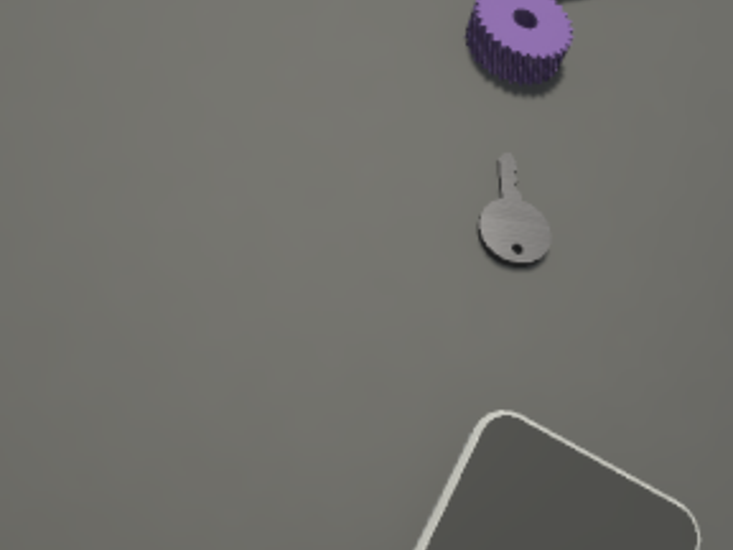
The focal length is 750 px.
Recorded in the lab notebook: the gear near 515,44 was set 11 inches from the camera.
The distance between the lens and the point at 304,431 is 8 inches.
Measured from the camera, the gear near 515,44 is 11 inches away.
